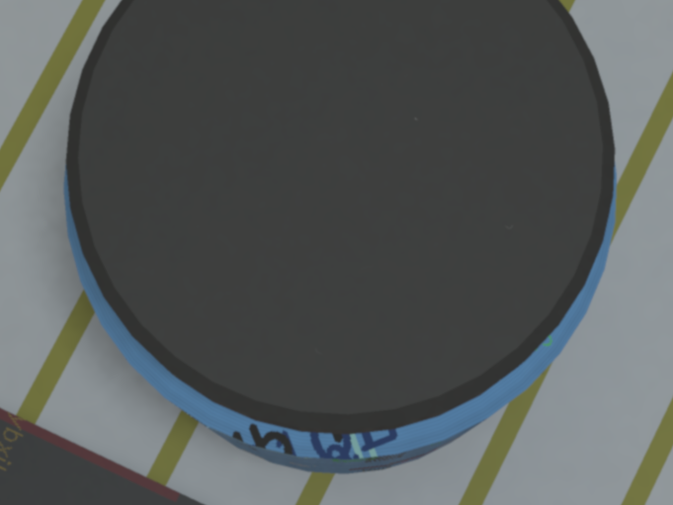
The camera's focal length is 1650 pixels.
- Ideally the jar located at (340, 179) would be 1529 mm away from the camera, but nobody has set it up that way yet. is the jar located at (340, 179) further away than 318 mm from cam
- No.
